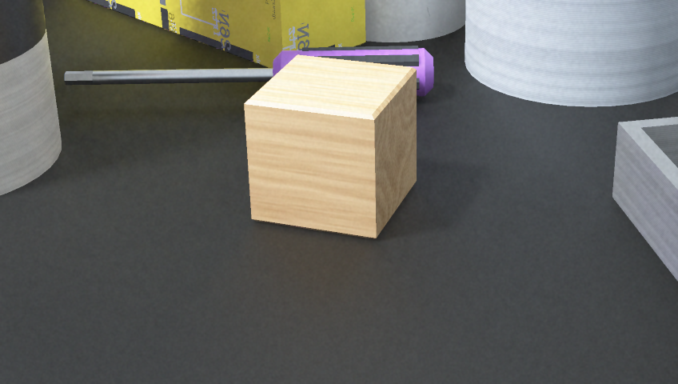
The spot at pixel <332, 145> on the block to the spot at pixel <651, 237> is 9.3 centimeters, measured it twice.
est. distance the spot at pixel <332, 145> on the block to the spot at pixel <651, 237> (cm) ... 9.3
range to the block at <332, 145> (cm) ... 36
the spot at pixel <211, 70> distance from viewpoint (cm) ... 46
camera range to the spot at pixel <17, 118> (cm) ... 39.8
